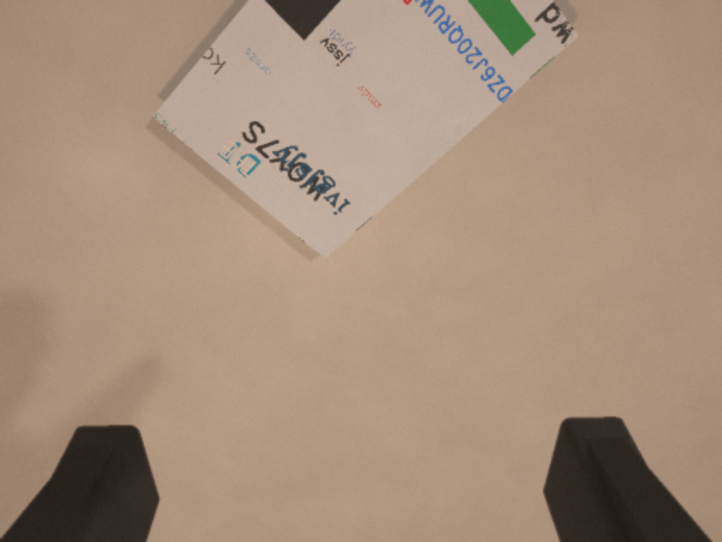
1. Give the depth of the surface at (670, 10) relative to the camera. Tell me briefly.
The surface at (670, 10) is at a depth of 292 millimetres.
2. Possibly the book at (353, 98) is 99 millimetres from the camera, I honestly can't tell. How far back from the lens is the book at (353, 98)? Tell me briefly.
Measured from the camera, the book at (353, 98) is 298 millimetres away.
